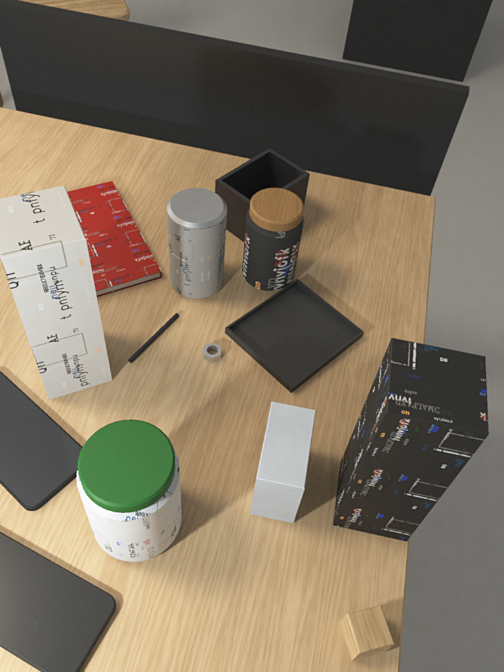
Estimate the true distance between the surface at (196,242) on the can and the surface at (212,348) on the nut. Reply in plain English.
approx 12 cm
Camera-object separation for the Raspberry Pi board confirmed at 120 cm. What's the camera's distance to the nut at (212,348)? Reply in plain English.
That's 71 cm.
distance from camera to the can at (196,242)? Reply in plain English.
Depth: 68 cm.
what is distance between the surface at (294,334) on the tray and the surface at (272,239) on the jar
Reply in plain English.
Around 11.5 cm.
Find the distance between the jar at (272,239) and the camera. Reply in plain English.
Around 70 cm.
